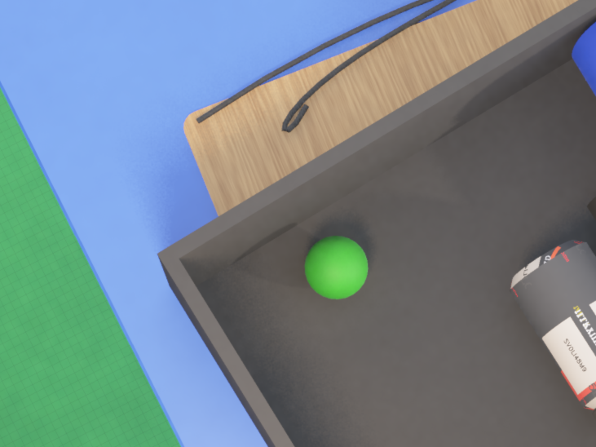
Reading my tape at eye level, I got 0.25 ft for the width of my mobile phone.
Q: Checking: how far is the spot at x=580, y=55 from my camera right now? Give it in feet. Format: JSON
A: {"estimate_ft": 6.1}
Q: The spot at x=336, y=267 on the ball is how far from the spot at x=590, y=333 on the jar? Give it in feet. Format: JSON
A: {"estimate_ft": 0.6}
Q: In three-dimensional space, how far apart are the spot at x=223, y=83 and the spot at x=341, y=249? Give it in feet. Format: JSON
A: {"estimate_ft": 0.5}
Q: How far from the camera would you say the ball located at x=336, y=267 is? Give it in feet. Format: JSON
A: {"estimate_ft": 6.1}
